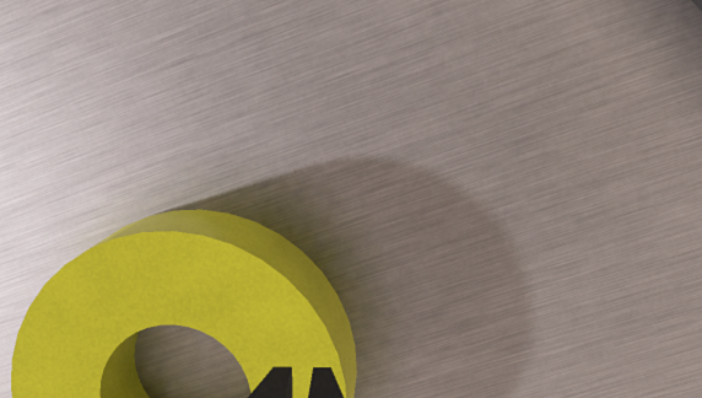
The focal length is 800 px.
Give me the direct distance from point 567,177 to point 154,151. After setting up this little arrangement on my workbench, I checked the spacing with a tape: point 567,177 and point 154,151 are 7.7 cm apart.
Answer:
7.7 cm
